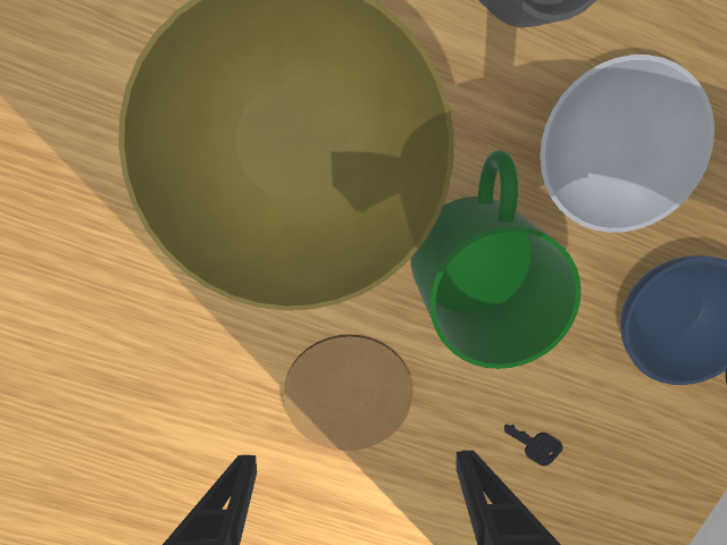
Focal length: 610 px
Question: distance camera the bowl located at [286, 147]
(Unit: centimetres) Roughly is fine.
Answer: 39 cm.

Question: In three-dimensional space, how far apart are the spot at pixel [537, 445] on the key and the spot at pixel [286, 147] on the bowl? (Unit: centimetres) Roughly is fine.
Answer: 30 cm.

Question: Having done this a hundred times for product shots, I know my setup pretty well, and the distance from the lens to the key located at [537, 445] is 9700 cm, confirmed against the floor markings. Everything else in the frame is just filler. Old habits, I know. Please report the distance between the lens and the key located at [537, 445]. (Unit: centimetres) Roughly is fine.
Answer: That 9700 cm doesn't fit this picture. I'd estimate 48 cm.

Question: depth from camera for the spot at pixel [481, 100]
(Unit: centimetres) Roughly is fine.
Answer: 40 cm.

